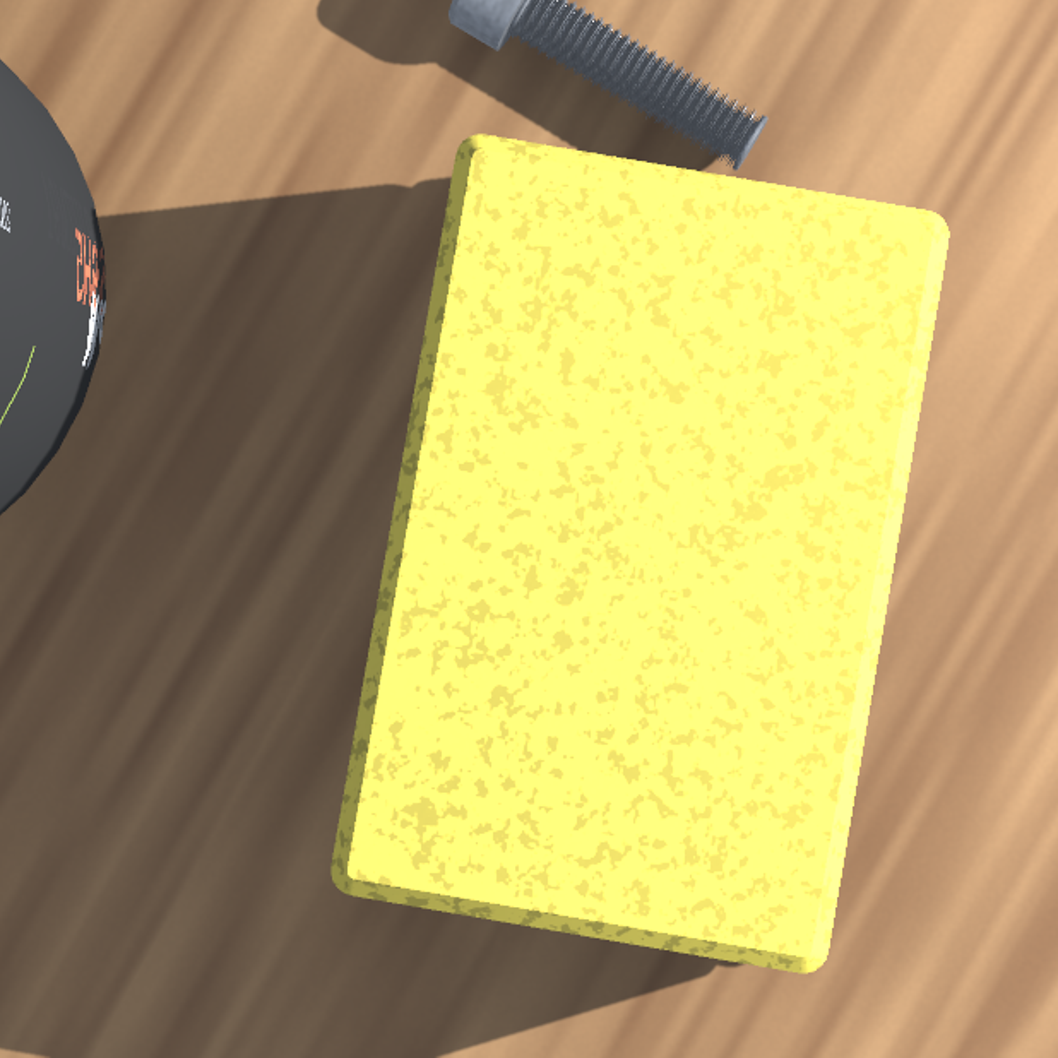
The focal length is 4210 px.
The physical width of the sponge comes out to 6 centimetres.
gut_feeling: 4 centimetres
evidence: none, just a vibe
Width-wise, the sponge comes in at 6 centimetres.
